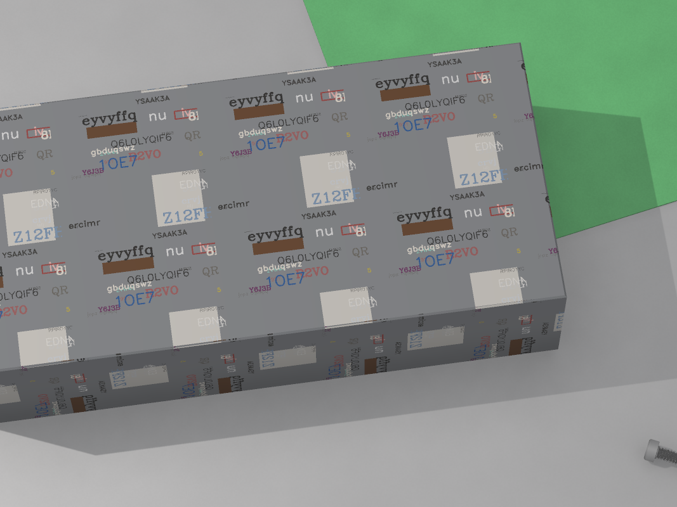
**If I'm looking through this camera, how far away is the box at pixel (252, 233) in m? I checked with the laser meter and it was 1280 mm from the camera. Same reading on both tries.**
1.28 m

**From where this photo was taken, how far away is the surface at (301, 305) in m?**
approximately 1.27 m

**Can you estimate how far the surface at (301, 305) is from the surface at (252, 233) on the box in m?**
approximately 0.04 m

